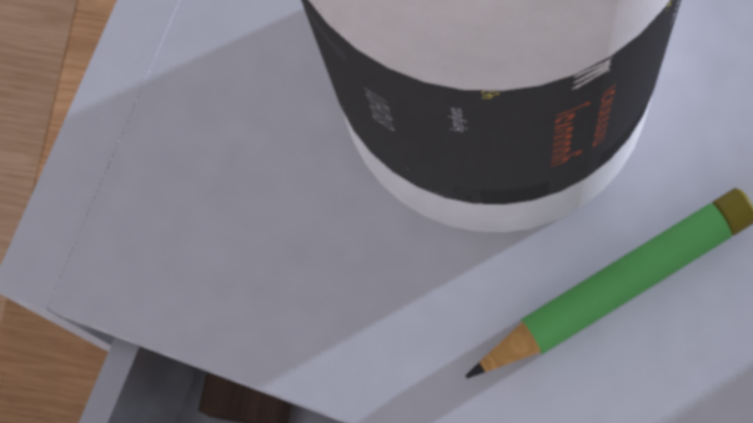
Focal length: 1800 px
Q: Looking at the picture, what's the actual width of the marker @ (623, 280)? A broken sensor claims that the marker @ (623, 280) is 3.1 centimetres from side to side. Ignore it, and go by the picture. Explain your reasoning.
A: Distance ≈ 49.3 cm
Endpoints: (598, 272), (619, 306)
Size in the image = √((619 − 598)² + (306 − 272)²) = 40 px
True size = distance × size in the image ÷ focal length = 49.3 × 40 ÷ 1800 = 1.1 cm
